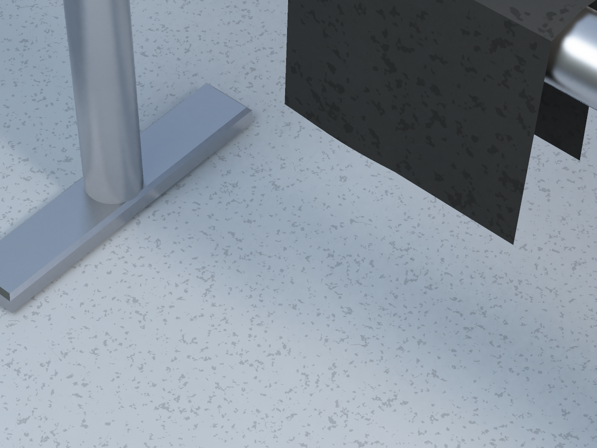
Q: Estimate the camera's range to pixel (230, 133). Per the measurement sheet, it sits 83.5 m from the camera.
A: 83.5 m can't be right. It looks like about 83.5 centimetres.
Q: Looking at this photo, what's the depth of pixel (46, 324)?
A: Maybe 76.1 centimetres.
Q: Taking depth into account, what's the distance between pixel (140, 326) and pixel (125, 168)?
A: About 7.3 centimetres apart.
